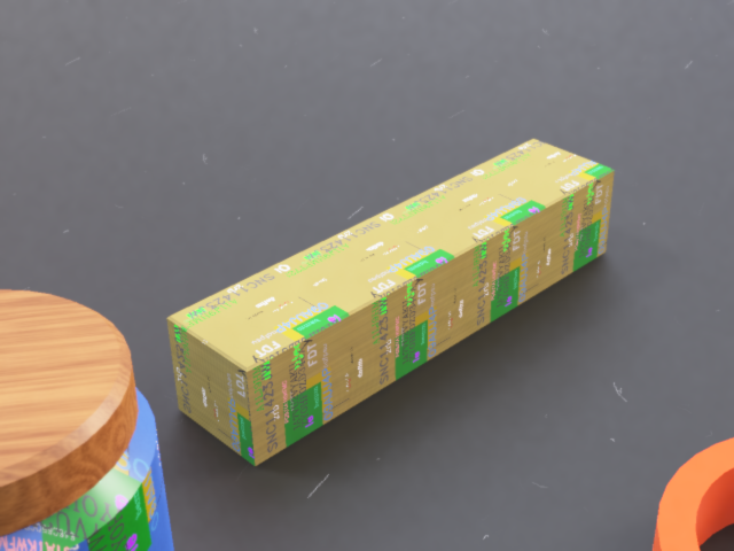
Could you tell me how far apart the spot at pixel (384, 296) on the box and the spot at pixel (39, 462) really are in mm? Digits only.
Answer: 189
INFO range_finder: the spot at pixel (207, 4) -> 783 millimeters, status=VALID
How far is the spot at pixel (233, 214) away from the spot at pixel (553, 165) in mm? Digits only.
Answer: 150
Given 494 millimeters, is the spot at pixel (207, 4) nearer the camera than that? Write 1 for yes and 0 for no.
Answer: 0
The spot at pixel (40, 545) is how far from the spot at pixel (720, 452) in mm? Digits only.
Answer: 213
